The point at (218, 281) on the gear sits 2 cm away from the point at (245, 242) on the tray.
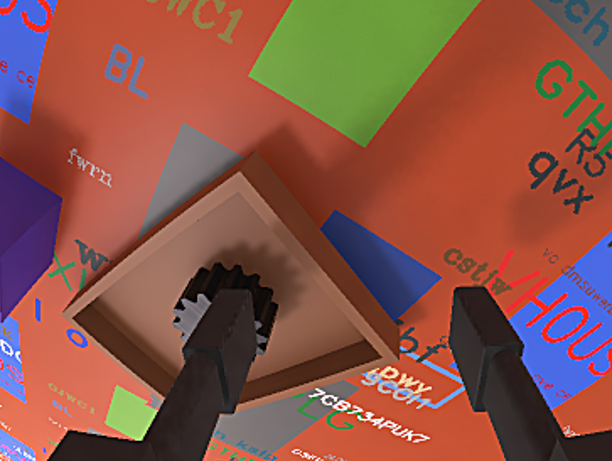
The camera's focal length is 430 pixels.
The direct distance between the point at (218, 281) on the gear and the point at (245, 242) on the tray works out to 2 cm.
